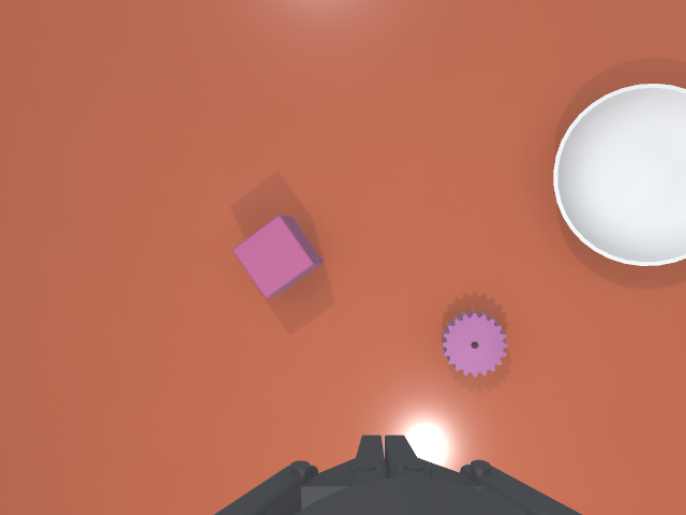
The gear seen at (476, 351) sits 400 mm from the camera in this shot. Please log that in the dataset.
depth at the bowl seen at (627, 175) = 399 mm
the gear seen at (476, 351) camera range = 400 mm
